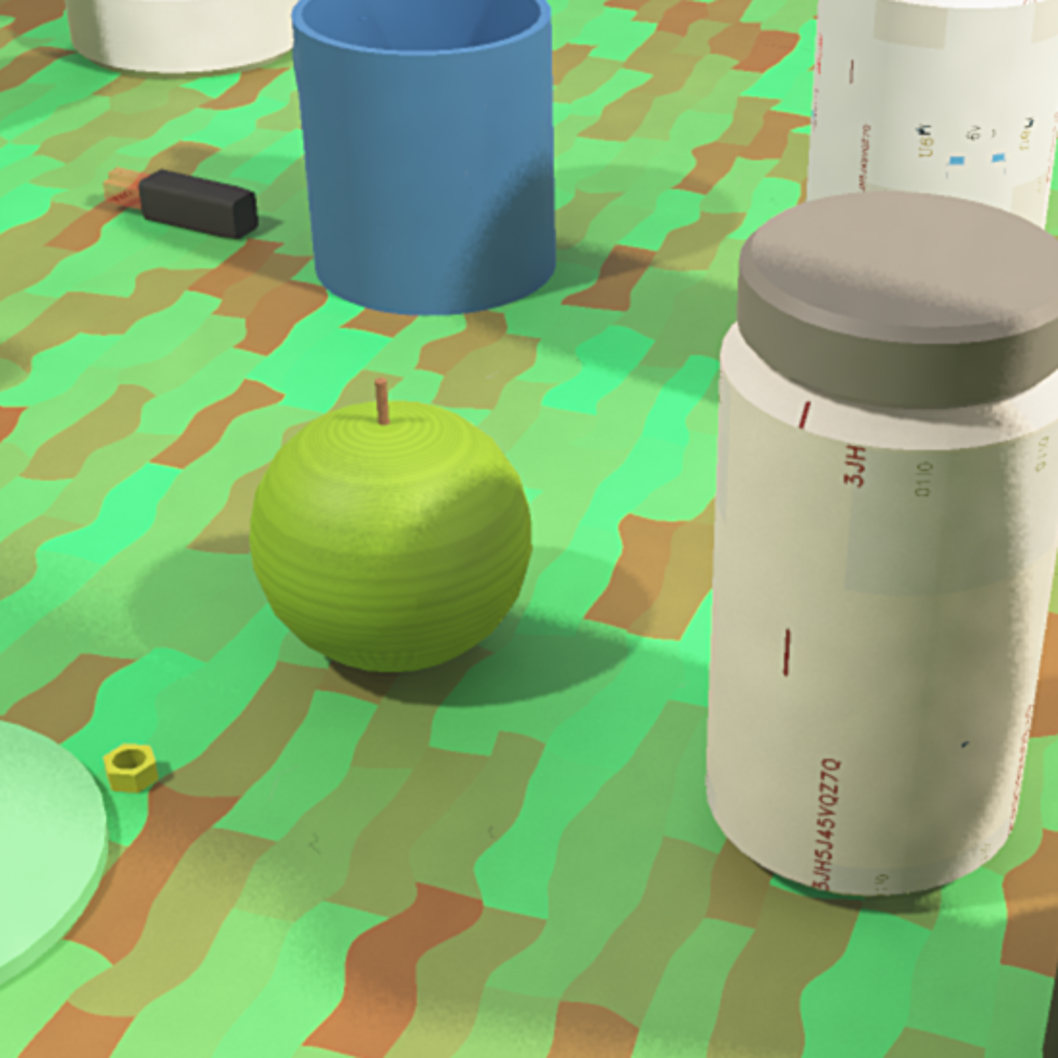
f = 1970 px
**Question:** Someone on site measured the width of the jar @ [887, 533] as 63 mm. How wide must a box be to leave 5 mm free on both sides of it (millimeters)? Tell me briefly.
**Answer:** It works out to 73 mm.

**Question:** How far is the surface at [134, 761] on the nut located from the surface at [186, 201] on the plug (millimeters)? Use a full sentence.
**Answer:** From the surface at [134, 761] on the nut to the surface at [186, 201] on the plug it is 280 mm.

